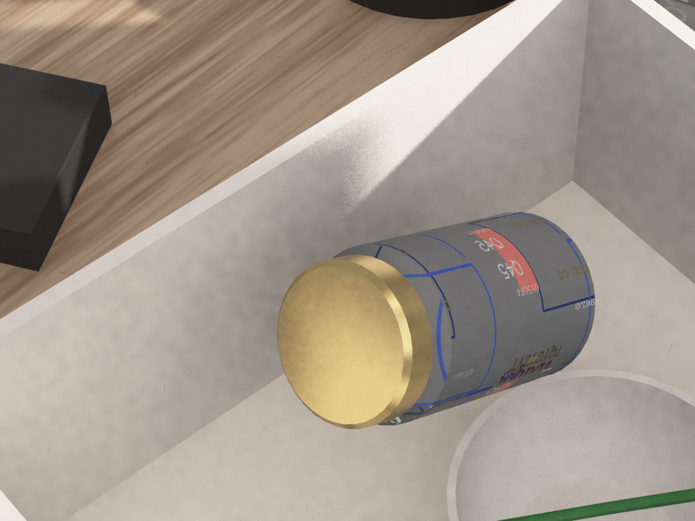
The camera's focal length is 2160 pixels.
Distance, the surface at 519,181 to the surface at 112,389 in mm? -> The distance is about 193 millimeters.
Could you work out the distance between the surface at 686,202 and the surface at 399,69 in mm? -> About 160 millimeters, straight-line.
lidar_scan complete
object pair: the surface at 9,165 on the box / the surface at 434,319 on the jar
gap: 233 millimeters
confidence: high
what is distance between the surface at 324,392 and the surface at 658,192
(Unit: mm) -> 185 millimeters
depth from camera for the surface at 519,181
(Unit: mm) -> 840 millimeters from the camera.
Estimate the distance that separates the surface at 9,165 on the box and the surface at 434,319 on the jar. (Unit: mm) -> Straight line: 233 millimeters.
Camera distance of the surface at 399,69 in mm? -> 913 millimeters.
